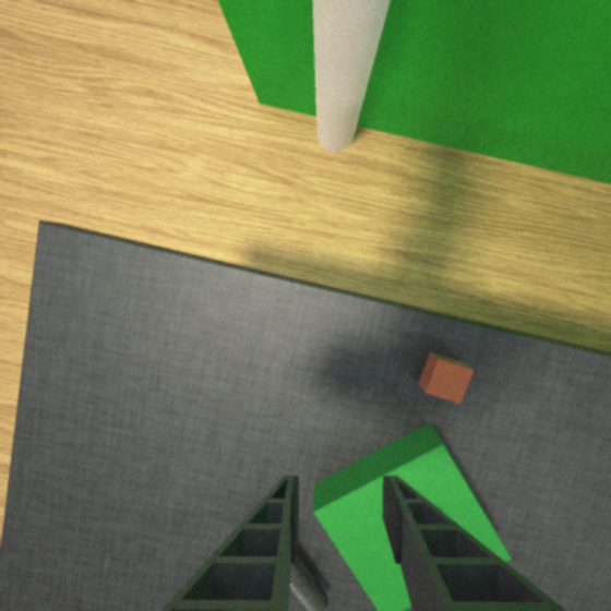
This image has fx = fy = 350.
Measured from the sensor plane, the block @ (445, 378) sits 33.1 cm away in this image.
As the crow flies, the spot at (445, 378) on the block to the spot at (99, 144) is 128.5 cm.
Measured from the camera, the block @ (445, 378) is 33.1 cm away.
